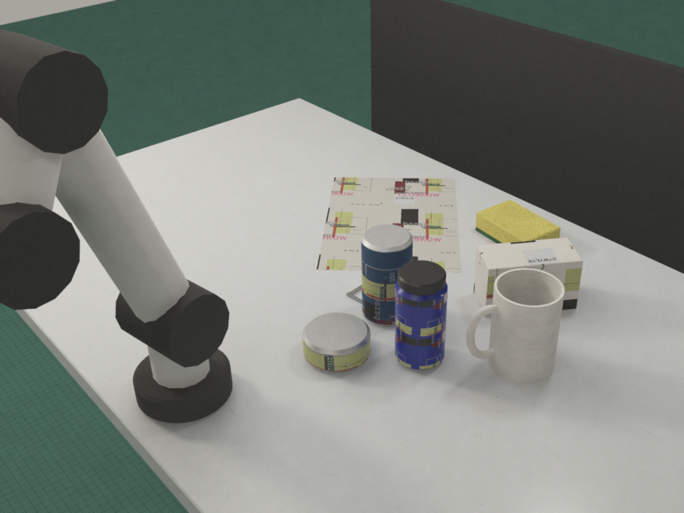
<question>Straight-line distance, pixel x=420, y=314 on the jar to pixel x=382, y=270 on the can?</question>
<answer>about 101 millimetres</answer>
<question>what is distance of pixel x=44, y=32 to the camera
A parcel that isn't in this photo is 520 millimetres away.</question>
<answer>about 4903 millimetres</answer>
